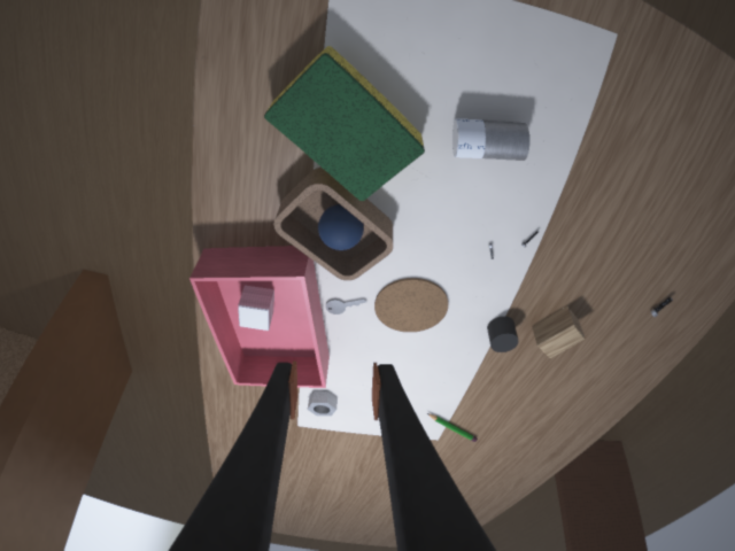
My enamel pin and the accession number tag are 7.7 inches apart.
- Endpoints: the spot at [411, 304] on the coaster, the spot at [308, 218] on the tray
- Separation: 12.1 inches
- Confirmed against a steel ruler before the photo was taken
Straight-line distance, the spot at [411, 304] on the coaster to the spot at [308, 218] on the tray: 12.1 inches.
